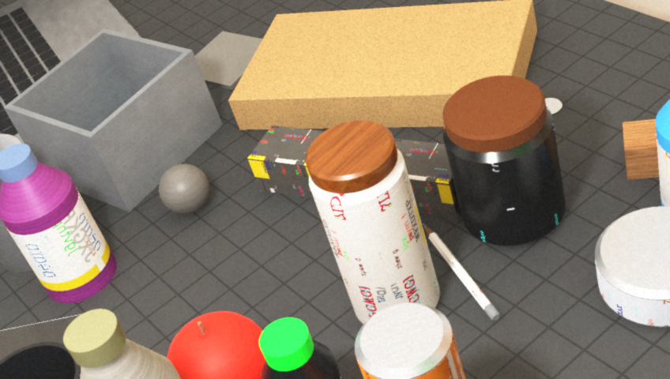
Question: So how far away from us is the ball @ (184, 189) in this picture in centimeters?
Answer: About 86.5 cm

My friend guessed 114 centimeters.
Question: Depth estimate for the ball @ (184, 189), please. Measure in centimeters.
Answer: About 86.5 cm

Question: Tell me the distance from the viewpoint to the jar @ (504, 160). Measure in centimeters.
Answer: About 70.9 cm

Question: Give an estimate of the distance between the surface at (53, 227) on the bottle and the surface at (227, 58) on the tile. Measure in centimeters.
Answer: About 32.5 cm

